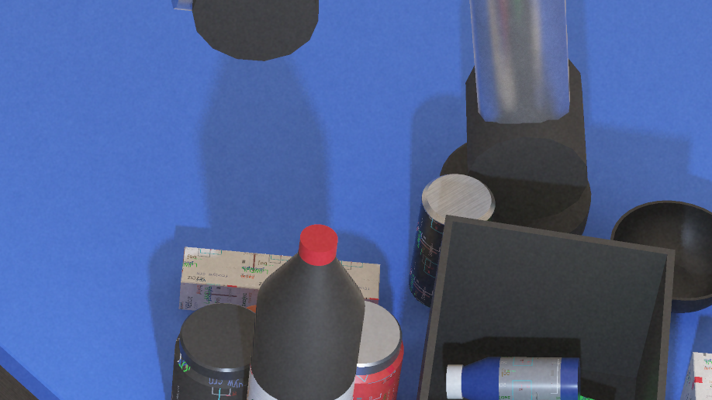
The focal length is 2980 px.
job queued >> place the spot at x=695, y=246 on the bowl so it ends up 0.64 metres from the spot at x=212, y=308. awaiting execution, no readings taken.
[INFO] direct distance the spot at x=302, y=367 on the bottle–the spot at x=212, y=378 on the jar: 0.14 metres.
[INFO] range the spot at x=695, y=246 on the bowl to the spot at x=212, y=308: 0.51 metres.
